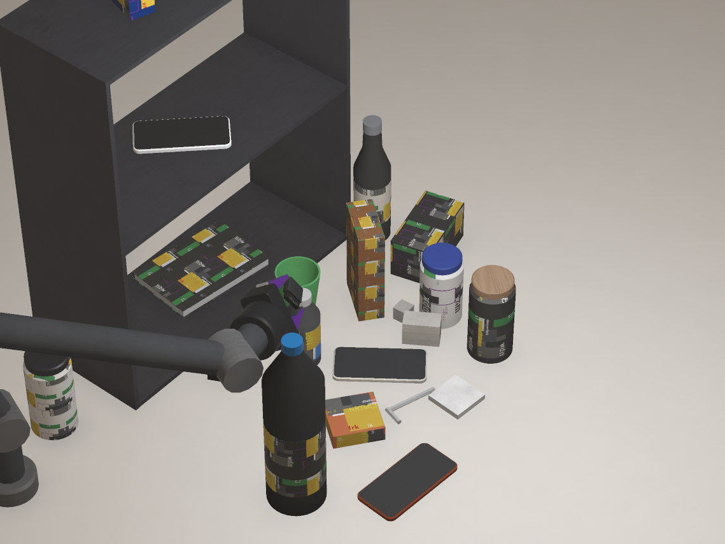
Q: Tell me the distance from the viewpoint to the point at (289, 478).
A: Approx. 3.42 m
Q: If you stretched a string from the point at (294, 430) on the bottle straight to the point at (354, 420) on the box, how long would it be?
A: Approx. 0.24 m
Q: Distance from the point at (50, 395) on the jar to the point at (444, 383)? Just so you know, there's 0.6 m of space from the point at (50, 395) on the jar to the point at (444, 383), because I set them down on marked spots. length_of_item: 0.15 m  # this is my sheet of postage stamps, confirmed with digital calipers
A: 0.6 m
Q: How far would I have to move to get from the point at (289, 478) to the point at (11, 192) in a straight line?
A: Approx. 0.86 m
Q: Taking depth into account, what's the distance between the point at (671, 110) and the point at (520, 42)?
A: Approx. 0.32 m
